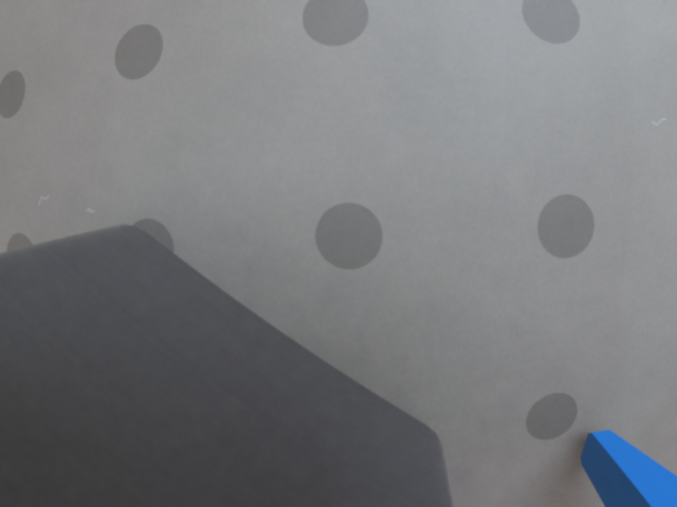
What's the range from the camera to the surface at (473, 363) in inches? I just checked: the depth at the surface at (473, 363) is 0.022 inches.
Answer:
That 0.022 inches doesn't fit this picture. I'd estimate 3.2 inches.
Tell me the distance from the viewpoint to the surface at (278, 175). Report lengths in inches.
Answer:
3.1 inches.
